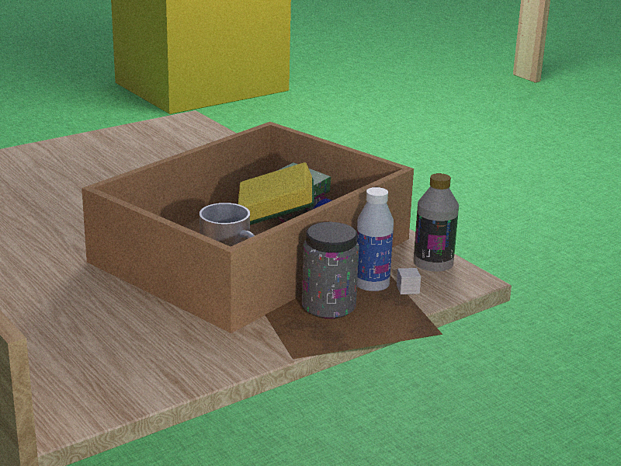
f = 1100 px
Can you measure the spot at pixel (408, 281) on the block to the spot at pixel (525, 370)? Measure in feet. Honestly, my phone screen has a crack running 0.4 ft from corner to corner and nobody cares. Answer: 3.6 ft
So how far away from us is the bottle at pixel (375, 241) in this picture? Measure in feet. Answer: 5.1 ft
